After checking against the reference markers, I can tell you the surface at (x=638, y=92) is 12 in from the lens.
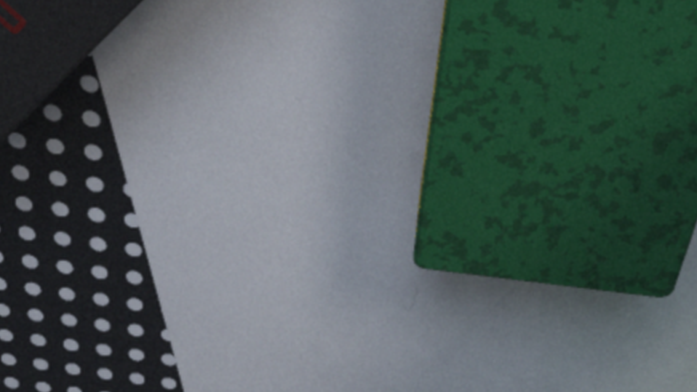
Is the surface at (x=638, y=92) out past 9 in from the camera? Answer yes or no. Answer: Yes.
